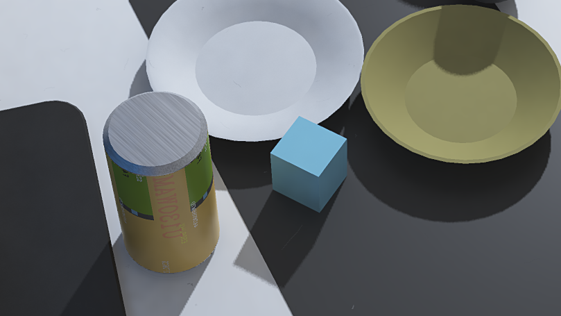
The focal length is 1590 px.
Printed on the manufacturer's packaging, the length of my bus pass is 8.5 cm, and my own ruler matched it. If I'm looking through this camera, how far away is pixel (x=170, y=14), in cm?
Roughly 118.5 cm

